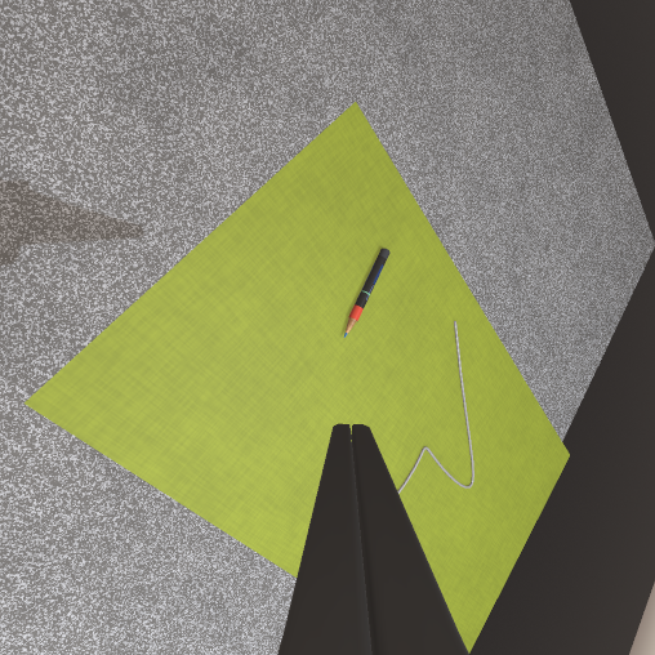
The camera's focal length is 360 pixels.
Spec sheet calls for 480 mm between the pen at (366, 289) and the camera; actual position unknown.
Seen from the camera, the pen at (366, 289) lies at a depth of 377 mm.
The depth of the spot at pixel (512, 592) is 2184 mm.
